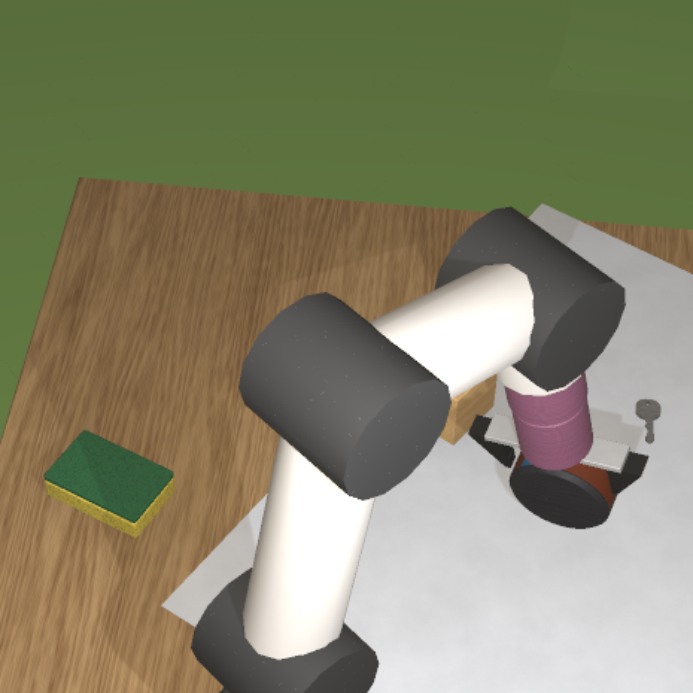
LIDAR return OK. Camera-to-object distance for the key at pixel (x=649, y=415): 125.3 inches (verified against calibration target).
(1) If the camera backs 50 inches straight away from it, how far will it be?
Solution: 175.3 inches.
